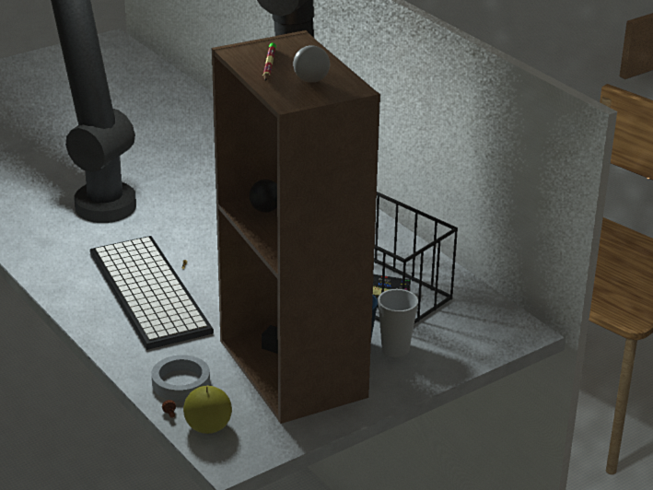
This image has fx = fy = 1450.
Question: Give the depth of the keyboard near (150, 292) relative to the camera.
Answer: 2.8 meters

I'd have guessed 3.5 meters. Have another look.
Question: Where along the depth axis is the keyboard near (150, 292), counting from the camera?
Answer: 2.8 meters

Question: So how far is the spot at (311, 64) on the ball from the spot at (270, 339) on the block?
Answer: 0.6 meters

